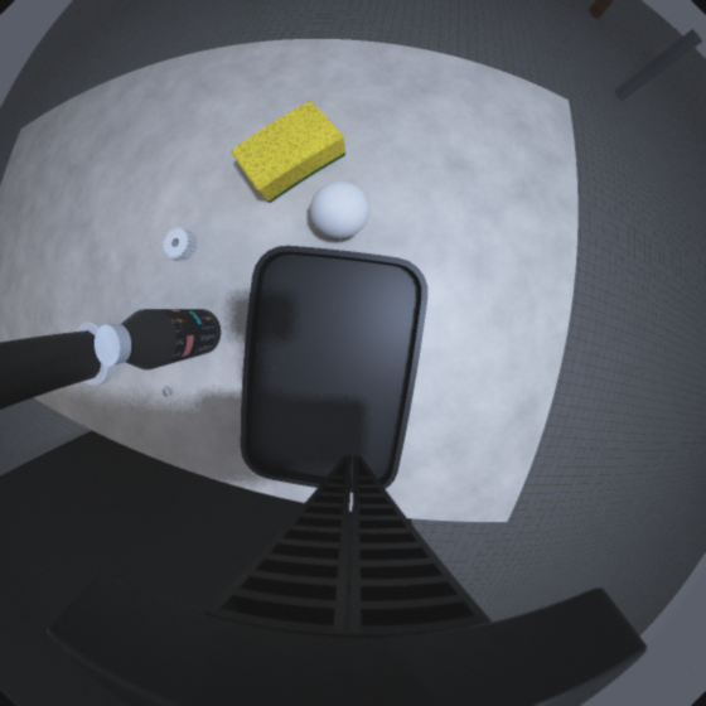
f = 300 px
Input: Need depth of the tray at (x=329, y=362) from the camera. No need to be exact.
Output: Somewhere near 31 cm.
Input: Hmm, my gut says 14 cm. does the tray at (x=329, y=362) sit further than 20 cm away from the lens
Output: Yes.
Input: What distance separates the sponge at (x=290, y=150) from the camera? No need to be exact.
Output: 25 cm.
